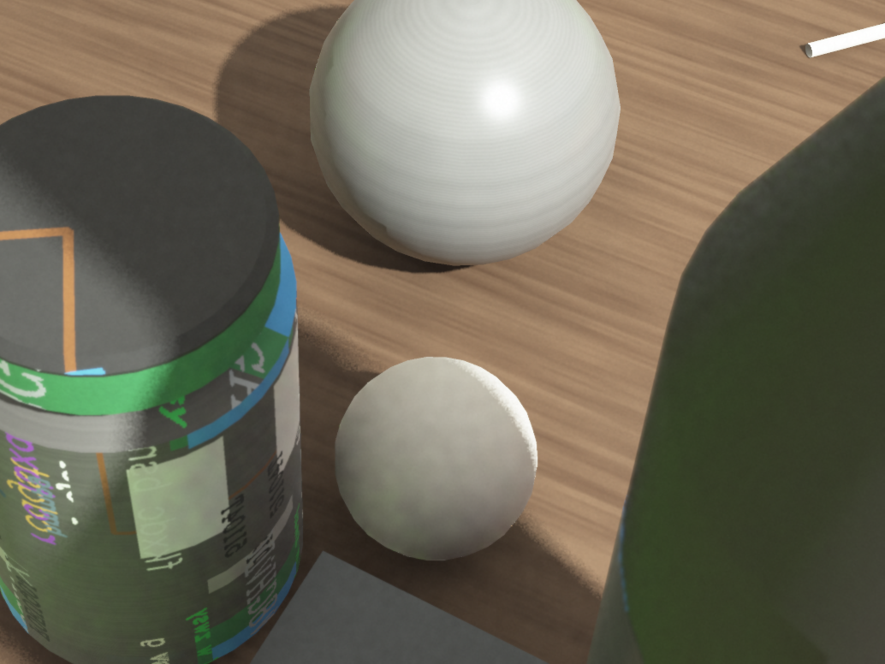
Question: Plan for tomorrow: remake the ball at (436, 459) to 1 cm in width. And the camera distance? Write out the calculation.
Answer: True size ≈ 3.9 cm
Opposite edges: (335, 458), (537, 458)
Size in pixels = 537 - 335 = 202 px
Focal length ≈ 1930 px
Distance from the camera = focal length × true size / size in pixels = 1930 × 3.9 / 202 = 37.3 cm
